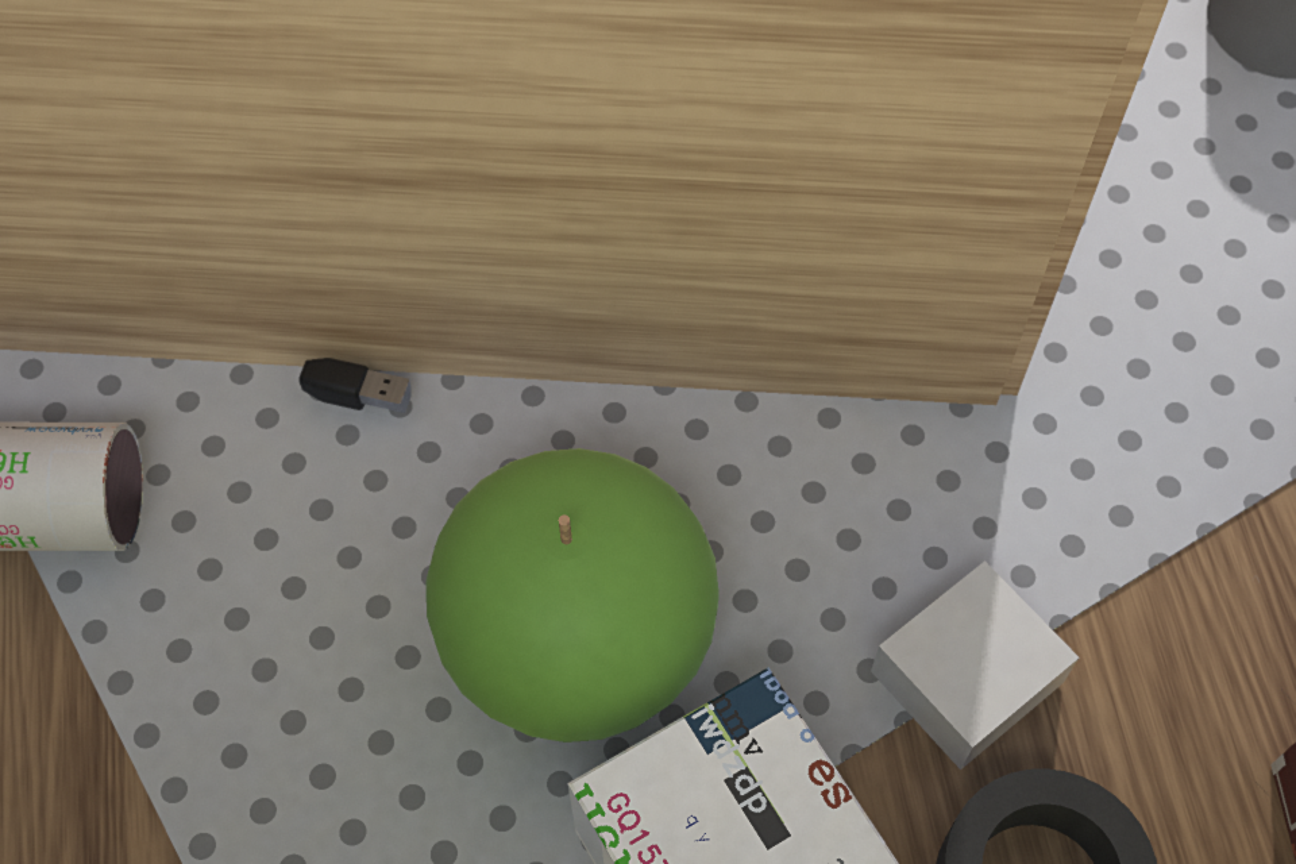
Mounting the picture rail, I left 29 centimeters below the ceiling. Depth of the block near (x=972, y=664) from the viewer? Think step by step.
Physical span ~ 3.9 cm
Endpoints: (912, 715), (1033, 611)
Apparent span = sqrt((1033 - 912)**2 + (715 - 611)**2) = 160 px
Focal length ~ 1720 px
Distance = focal length * physical span / apparent span = 1720 * 3.9 / 160 = 41.9 cm
